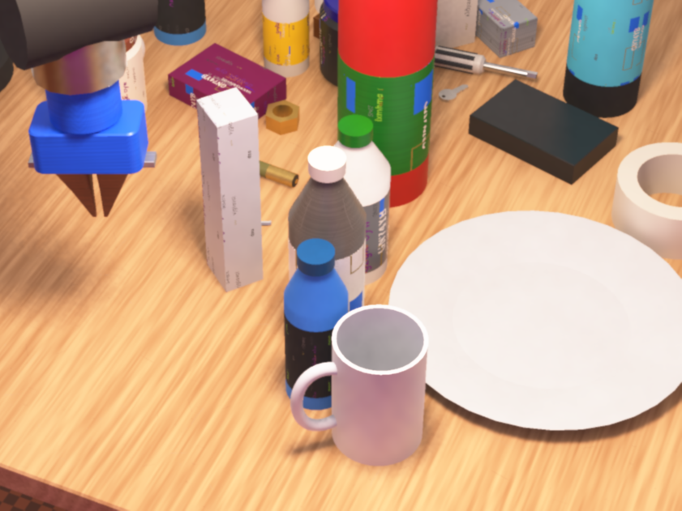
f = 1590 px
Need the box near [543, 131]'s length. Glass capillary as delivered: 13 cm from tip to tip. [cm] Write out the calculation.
Depth ≈ 156.4 cm
Edge pixels: (483, 103), (600, 158)
Size in the image = sqrt((600 - 483)^2 + (158 - 103)^2) = 129 px
Actual size = depth * size in the image / focal length = 156.4 * 129 / 1590 = 12.7 cm
